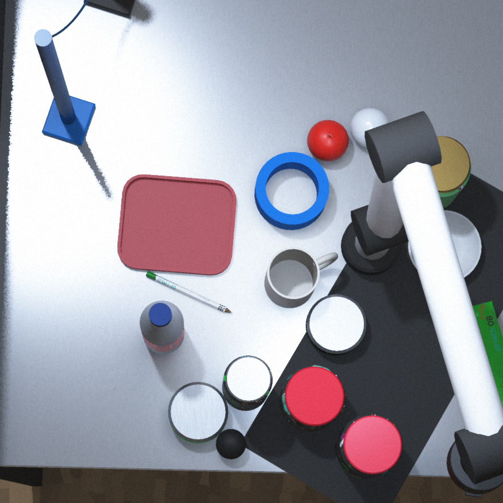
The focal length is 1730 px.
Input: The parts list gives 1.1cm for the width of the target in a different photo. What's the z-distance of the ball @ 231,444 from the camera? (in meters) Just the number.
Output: 2.42
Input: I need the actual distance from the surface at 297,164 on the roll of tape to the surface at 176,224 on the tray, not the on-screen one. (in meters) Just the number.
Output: 0.19
